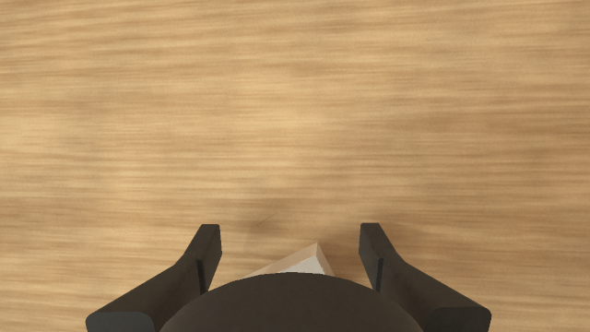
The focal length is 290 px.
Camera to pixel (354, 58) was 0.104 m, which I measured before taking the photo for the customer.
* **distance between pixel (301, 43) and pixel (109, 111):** 0.082 m
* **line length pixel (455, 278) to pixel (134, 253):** 0.126 m
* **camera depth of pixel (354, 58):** 0.104 m
